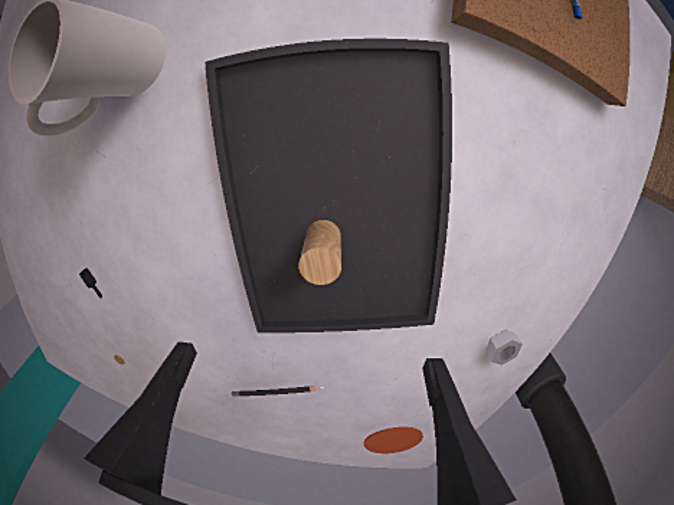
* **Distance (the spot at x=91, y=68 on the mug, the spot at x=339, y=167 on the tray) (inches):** 7.7
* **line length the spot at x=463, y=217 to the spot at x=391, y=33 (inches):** 6.5
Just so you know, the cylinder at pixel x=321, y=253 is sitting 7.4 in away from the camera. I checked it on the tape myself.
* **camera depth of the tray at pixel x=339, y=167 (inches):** 8.4
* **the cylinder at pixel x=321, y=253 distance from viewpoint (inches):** 7.4
